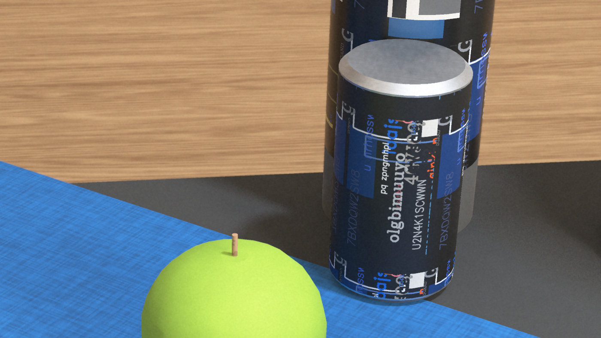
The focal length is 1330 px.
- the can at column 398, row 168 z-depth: 25.2 in
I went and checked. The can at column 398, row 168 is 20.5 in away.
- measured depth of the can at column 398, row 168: 20.5 in
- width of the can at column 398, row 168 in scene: 2.1 in
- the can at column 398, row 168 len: 4.3 in
